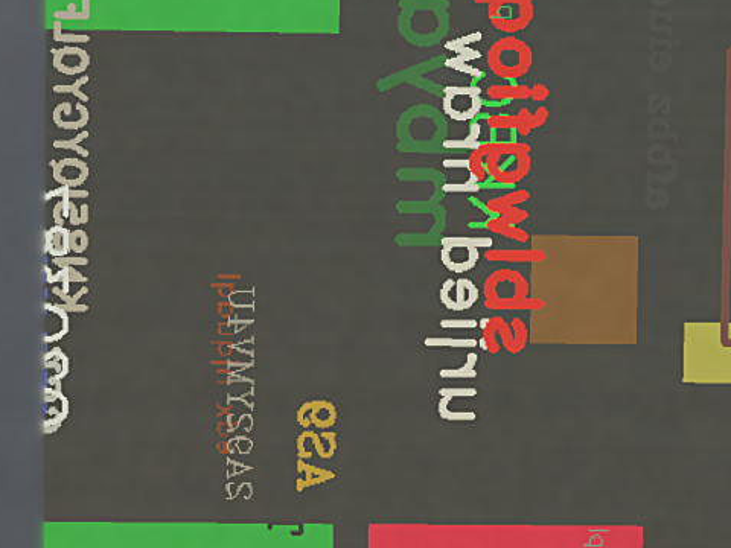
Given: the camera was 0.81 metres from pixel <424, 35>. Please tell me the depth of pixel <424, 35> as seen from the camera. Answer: 0.81 metres
